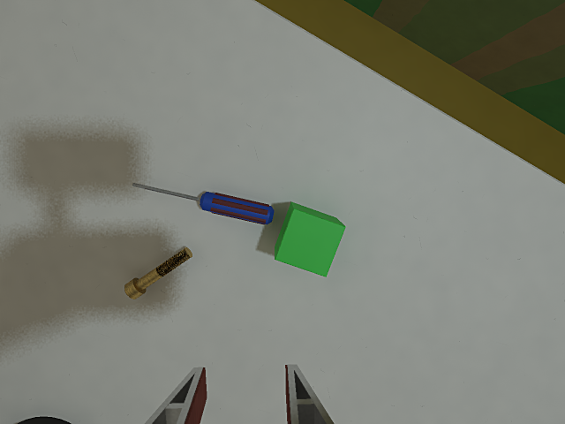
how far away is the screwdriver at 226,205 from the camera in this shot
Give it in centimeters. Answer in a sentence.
The depth of the screwdriver at 226,205 is 27.5cm.
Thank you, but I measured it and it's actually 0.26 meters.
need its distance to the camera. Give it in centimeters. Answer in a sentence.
The distance between the lens and the screwdriver at 226,205 is 26cm.
